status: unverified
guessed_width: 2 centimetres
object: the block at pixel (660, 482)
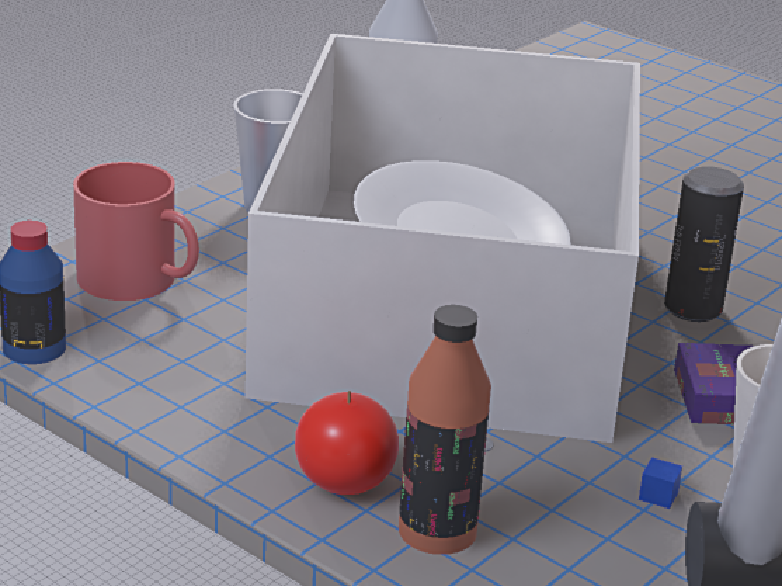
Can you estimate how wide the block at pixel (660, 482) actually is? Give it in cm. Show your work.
Depth ~ 130.3 cm
Edge pixels: (641, 477), (678, 488)
Size in the image = sqrt((678 - 641)**2 + (488 - 477)**2) = 39 px
Focal length ~ 1730 px
True size = depth * size in the image / focal length = 130.3 * 39 / 1730 = 2.9 cm
